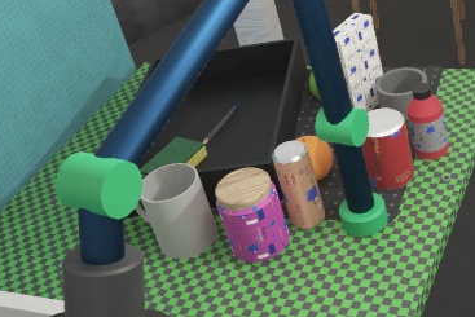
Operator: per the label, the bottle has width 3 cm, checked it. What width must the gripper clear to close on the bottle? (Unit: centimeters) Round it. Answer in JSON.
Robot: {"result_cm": 3}
